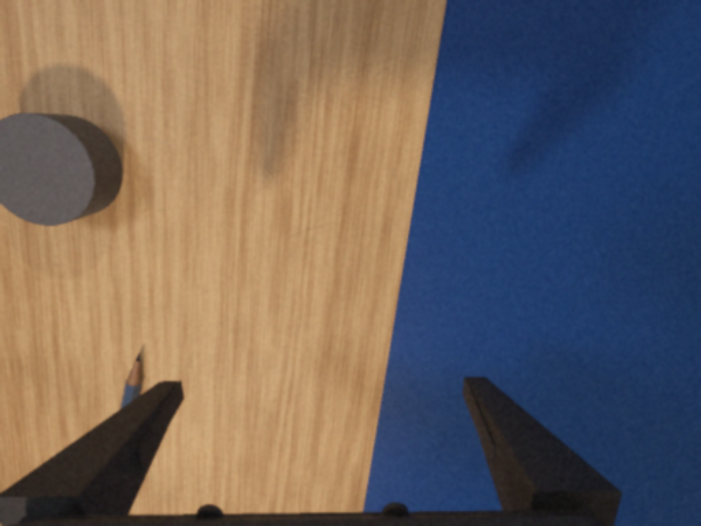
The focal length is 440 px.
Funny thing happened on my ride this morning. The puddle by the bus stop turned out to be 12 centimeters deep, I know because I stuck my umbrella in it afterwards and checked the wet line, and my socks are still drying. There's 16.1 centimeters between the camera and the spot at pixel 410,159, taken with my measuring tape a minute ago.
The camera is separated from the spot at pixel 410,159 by 16.1 centimeters.
